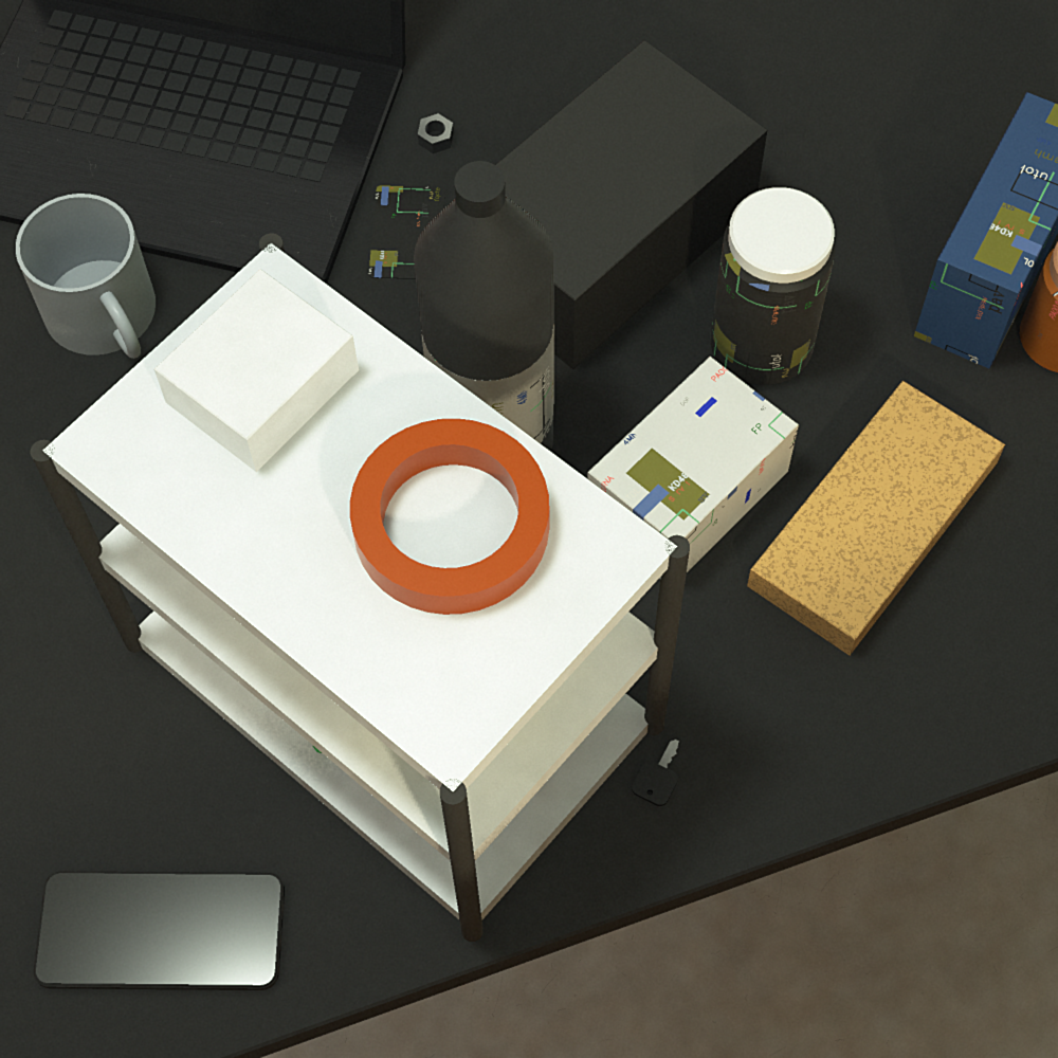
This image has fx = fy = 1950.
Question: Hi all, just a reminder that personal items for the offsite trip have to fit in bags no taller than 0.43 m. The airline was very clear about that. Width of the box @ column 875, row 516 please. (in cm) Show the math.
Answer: Distance ≈ 137.0 cm
Edges: (825, 476), (926, 554)
Size in the image = √((926 − 825)² + (554 − 476)²) = 128 px
True size = distance × size in the image / focal length = 137.0 × 128 / 1950 = 9.0 cm
